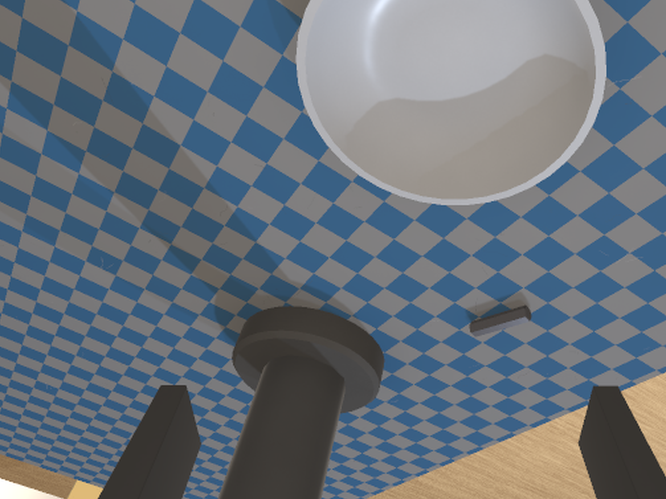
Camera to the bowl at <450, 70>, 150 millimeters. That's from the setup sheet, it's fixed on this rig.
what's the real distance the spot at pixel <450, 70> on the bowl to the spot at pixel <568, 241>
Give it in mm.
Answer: Around 74 millimeters
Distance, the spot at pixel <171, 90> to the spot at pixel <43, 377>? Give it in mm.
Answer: Around 238 millimeters
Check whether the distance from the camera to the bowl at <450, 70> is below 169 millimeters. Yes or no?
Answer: Yes
